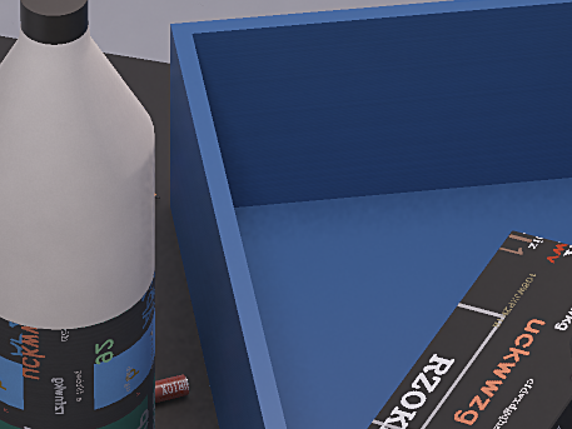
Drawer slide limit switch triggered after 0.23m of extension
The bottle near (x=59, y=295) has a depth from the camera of 1.95m.
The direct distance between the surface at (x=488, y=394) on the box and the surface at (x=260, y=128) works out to 0.25m.
